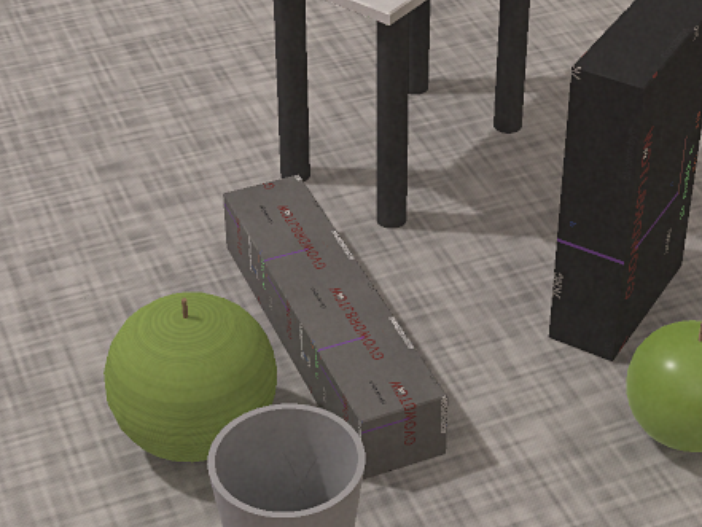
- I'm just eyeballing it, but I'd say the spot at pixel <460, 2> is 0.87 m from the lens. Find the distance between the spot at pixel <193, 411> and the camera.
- 0.762 m
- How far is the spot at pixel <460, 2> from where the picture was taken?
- 1.146 m
